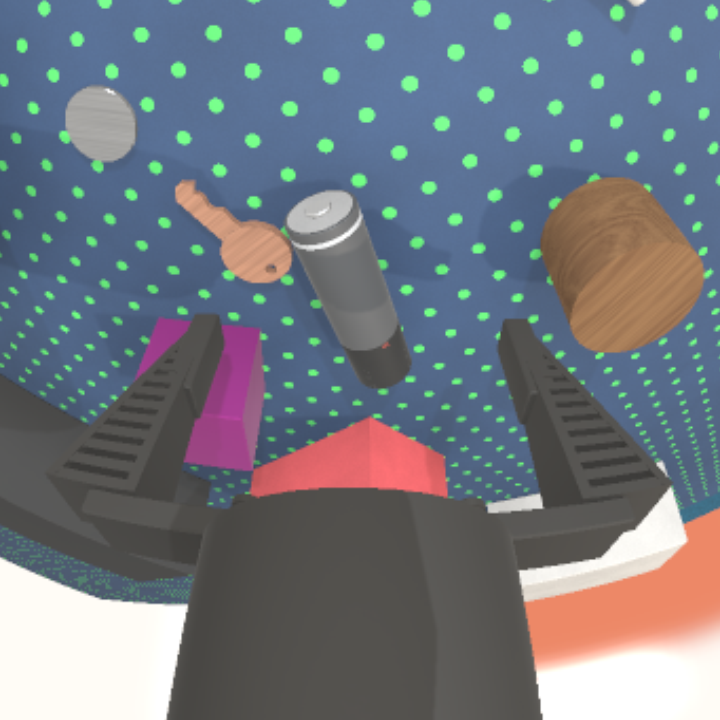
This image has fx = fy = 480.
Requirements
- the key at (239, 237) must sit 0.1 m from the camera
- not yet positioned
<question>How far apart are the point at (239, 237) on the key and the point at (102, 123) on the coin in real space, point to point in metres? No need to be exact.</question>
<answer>0.05</answer>
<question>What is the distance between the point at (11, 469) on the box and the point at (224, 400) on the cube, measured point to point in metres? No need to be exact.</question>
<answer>0.15</answer>
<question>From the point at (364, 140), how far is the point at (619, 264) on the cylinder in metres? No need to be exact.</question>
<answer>0.08</answer>
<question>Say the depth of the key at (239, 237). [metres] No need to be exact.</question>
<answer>0.14</answer>
